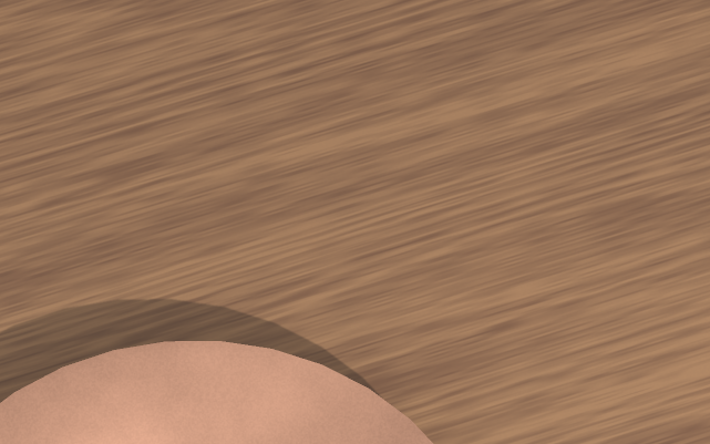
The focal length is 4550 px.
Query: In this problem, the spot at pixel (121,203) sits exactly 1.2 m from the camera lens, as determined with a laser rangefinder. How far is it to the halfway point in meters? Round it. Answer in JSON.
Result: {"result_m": 0.6}
